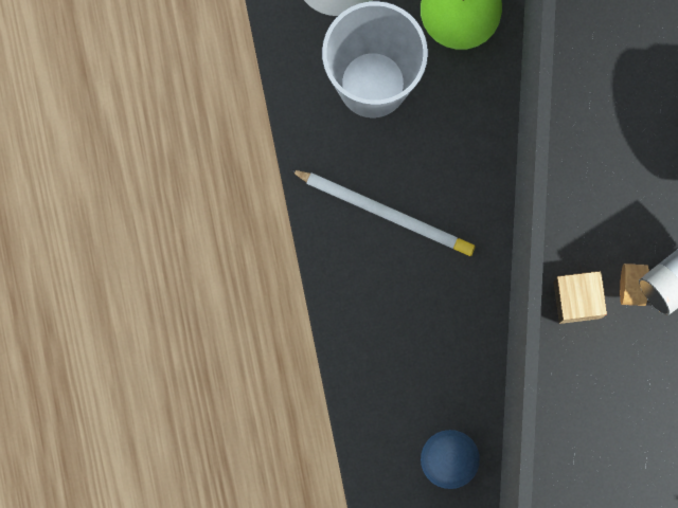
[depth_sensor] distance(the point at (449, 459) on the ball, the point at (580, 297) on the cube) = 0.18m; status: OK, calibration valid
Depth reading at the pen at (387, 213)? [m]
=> 1.86m
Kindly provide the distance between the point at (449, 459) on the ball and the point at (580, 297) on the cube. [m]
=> 0.18m
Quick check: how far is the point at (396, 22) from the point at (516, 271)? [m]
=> 0.24m
